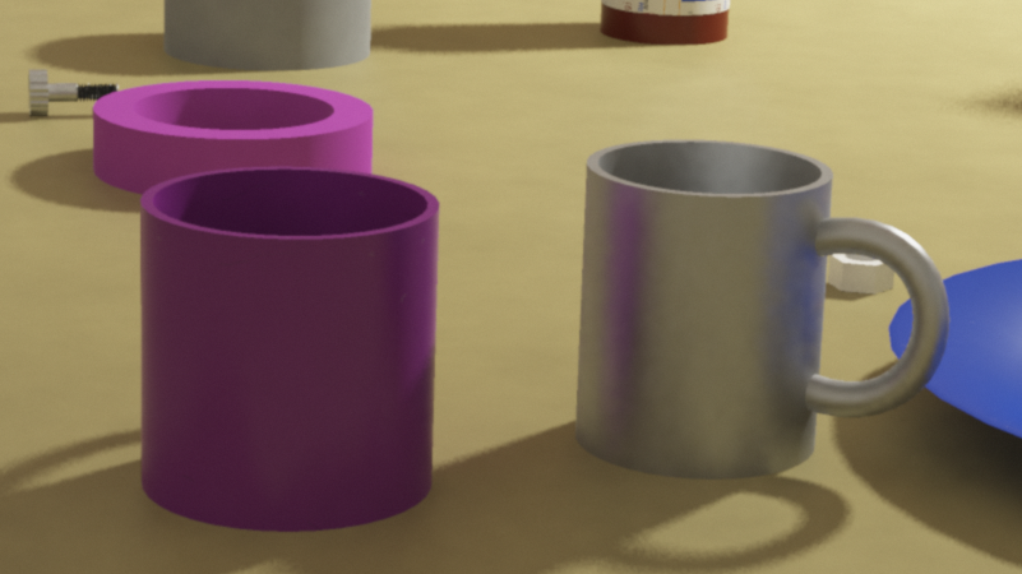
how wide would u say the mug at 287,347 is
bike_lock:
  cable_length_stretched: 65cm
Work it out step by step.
Depth ≈ 69.7 cm
Edge pixels: (140, 349), (434, 349)
Apparent size = 434 - 140 = 294 px
Focal length ≈ 2750 px
Physical size = depth * apparent size / focal length = 69.7 * 294 / 2750 = 7.5 cm
